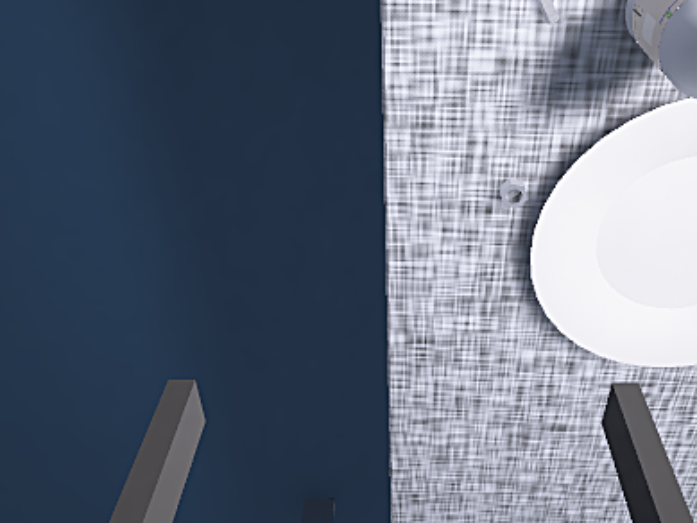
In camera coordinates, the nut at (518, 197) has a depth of 41 centimeters.
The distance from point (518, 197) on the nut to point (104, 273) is 141.8 centimeters.
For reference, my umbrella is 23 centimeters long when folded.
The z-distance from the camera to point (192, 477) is 209.3 centimeters.
